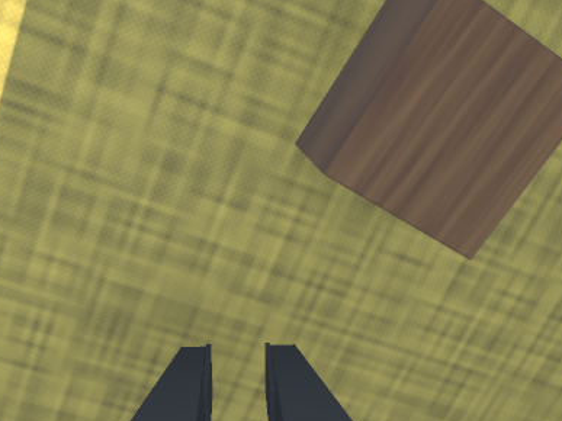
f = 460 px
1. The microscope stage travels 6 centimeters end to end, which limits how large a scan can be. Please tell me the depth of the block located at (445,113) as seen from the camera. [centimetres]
The block located at (445,113) sits about 8.3 centimeters away.
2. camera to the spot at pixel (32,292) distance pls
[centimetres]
The depth is 11.1 centimeters.
